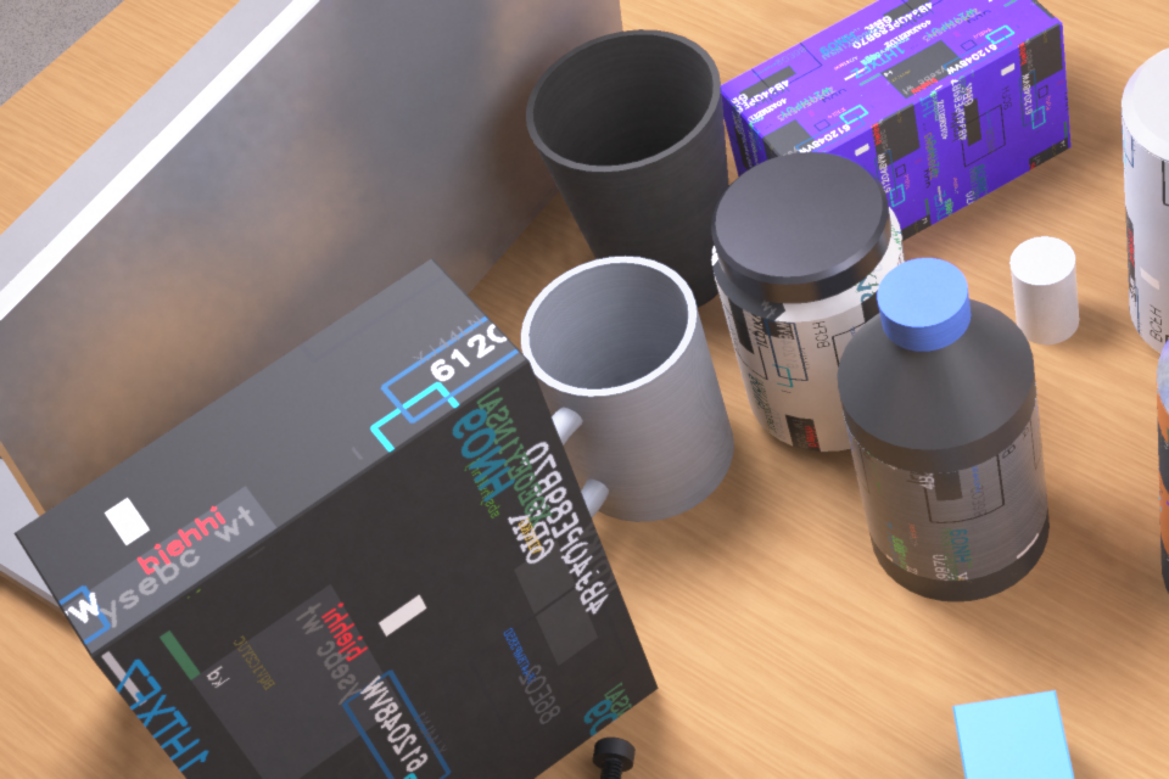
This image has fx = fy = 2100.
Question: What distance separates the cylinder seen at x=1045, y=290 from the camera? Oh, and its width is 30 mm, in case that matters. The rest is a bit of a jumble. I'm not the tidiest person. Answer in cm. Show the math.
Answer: Physical size = 3.0 cm (given)
Endpoints: (1013, 293), (1077, 288)
Apparent size = sqrt((1077 - 1013)^2 + (293 - 288)^2) = 64 px
Distance from the camera = focal length * physical size / apparent size = 2100 * 3.0 / 64 = 98.4 cm
